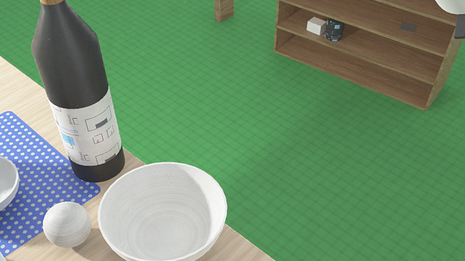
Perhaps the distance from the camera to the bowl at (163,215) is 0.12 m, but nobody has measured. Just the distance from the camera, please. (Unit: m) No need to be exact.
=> approx. 0.78 m
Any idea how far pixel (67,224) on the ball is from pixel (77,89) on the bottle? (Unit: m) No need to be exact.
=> approx. 0.19 m
